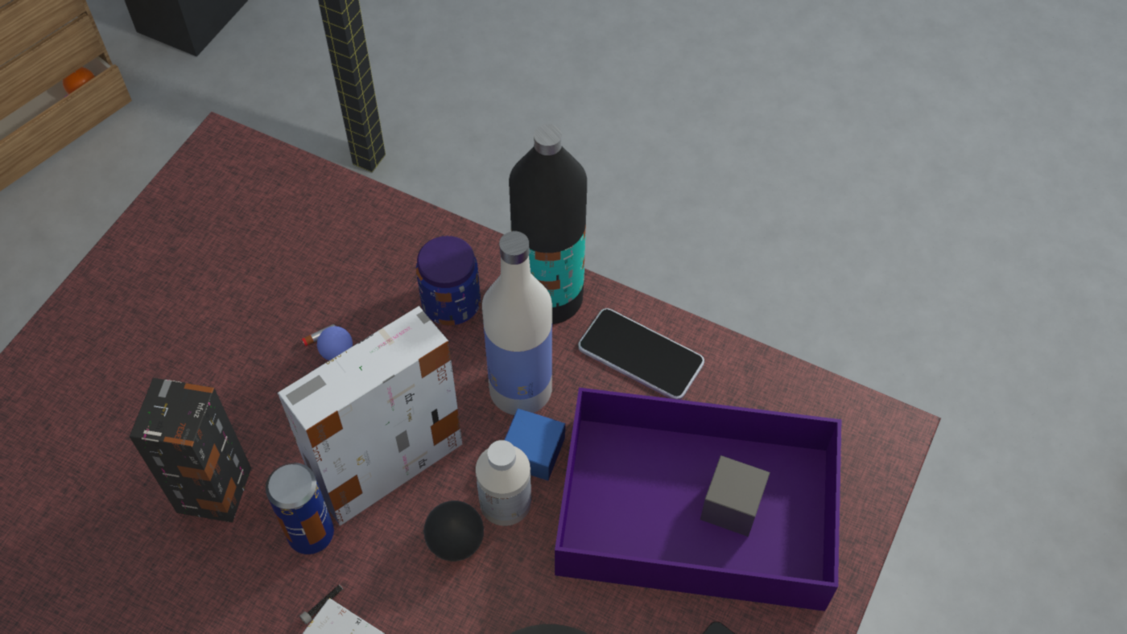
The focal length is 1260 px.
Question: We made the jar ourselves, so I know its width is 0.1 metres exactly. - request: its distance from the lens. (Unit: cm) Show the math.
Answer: Physical size ≈ 10.0 cm (your figure)
Edge pixels: (418, 283), (478, 277)
Size in the image = √((478 - 418)² + (283 - 277)²) = 60 px
Distance from the camera = focal length × physical size / size in the image = 1260 × 10.0 / 60 = 210.0 cm
